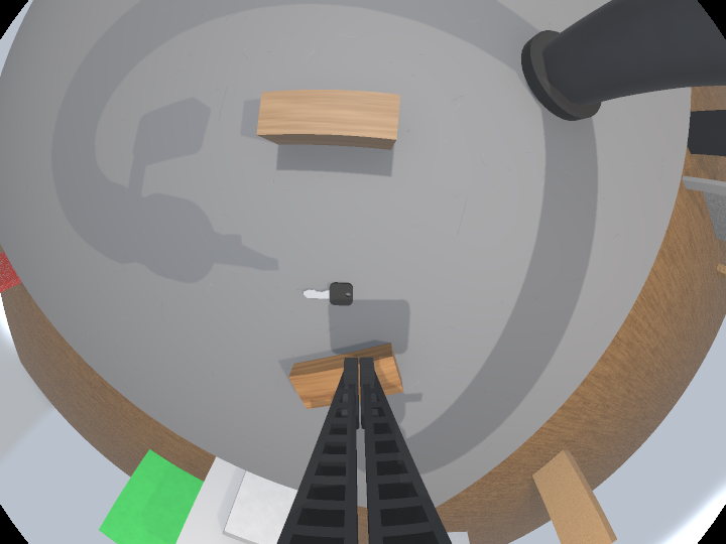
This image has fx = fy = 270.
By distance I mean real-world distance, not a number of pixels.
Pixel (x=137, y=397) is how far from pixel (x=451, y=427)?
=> approx. 0.474 meters
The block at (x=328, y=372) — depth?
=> approx. 0.224 meters
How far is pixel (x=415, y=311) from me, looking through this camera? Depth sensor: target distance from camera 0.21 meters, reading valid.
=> 0.21 meters
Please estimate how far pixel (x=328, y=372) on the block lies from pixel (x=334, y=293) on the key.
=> approx. 0.065 meters
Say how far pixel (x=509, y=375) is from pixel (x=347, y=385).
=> approx. 0.215 meters
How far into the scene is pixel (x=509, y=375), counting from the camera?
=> approx. 0.23 meters
